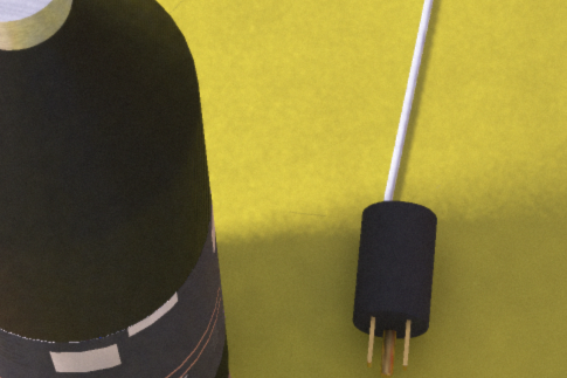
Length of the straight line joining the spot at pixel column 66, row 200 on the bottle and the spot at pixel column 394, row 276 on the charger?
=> approx. 9.5 in
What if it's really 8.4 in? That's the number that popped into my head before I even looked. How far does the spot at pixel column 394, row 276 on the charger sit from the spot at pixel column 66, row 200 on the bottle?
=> approx. 9.5 in
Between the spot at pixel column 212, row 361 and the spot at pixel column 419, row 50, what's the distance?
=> approx. 6.7 in
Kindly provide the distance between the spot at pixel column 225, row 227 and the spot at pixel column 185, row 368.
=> approx. 4.8 in
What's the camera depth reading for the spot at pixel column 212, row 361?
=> approx. 32.2 in
